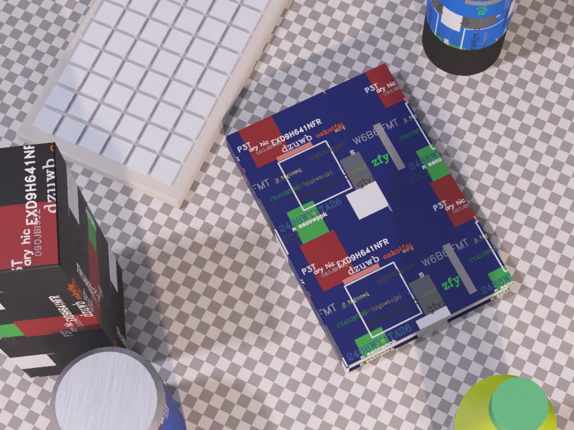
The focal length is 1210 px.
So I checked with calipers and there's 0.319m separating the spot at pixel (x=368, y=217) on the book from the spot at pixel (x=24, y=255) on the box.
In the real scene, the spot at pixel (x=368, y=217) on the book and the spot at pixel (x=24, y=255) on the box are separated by 0.319m, point to point.
